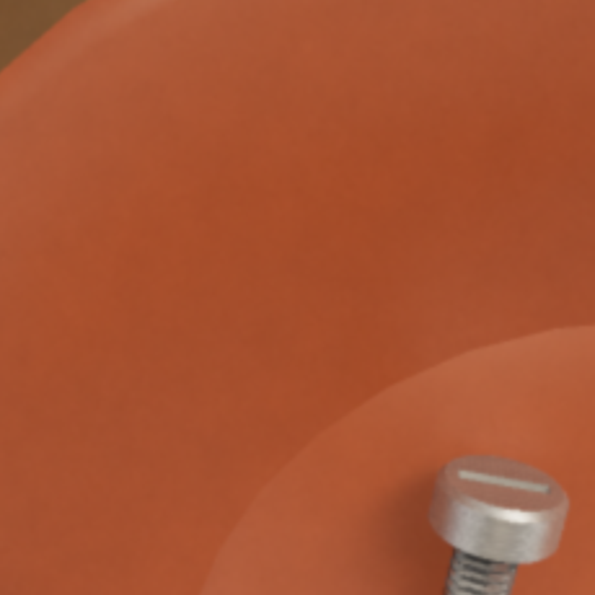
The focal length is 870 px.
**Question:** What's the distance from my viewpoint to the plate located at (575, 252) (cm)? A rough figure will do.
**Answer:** 9 cm.

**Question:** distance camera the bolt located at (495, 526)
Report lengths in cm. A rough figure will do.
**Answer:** 9 cm.

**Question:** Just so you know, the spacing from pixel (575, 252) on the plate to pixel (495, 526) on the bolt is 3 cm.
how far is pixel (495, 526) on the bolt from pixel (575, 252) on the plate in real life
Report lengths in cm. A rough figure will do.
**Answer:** 3 cm.

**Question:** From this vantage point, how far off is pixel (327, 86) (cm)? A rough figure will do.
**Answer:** 8 cm.

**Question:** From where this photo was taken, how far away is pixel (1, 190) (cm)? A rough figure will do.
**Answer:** 8 cm.

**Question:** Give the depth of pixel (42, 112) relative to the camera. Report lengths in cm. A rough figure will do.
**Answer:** 8 cm.

